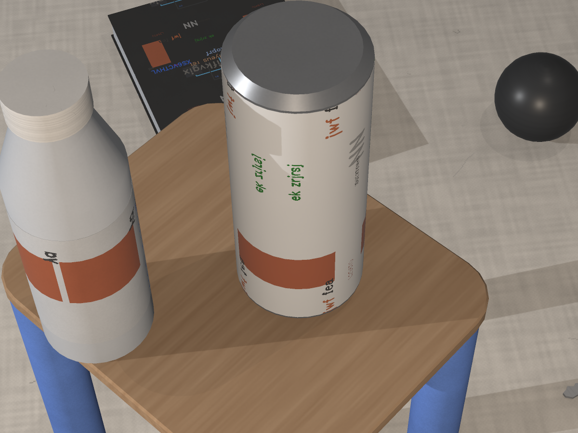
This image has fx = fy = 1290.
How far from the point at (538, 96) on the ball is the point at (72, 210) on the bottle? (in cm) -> 44cm
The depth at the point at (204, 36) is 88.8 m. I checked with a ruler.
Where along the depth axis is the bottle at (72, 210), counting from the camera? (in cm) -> 44.1cm
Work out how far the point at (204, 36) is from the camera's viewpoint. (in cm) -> I think there's been a mix-up: it looks like 88.8cm, not 88.8 m.
